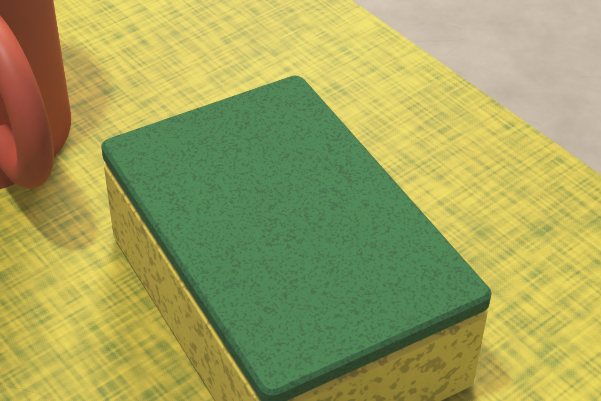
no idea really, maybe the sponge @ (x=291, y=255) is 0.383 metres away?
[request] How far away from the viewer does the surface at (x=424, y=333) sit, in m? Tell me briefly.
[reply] The range from the camera to the surface at (x=424, y=333) is 0.285 meters.
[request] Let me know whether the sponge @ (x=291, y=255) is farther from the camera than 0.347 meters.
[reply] No
